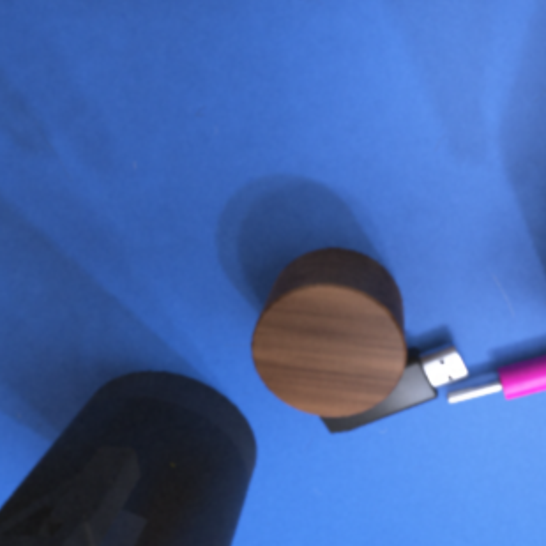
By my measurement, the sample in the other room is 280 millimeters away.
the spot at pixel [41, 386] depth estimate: 198 millimeters
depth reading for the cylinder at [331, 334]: 138 millimeters
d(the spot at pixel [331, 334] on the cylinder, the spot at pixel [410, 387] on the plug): 41 millimeters
